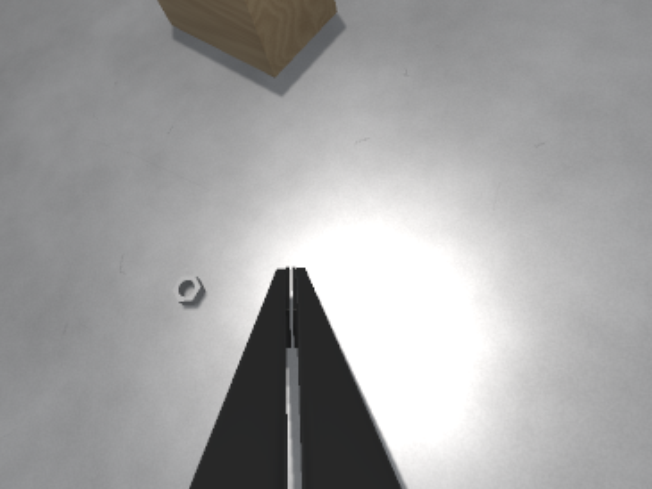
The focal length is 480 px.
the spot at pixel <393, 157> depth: 7.3 inches
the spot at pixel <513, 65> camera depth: 7.6 inches
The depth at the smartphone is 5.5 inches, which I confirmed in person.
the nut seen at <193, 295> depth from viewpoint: 6.7 inches
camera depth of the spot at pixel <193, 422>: 6.2 inches
